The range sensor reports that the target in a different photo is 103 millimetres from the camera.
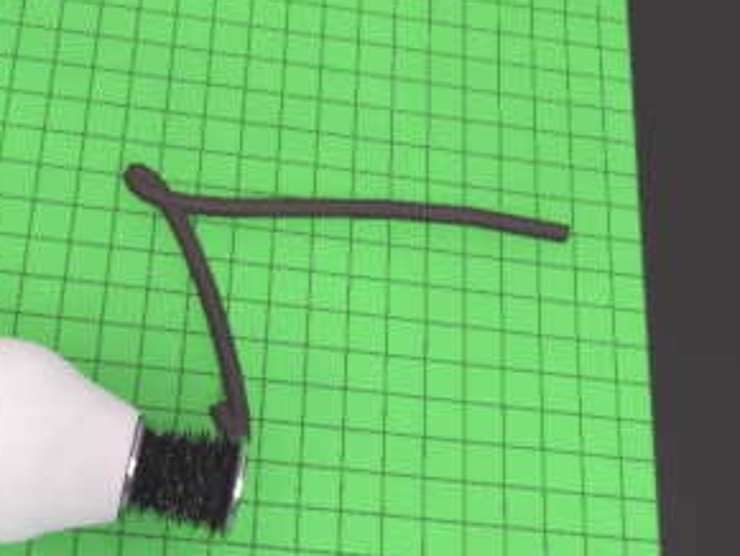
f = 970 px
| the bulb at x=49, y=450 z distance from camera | 193 millimetres |
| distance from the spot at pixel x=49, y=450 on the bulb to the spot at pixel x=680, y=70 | 1112 millimetres |
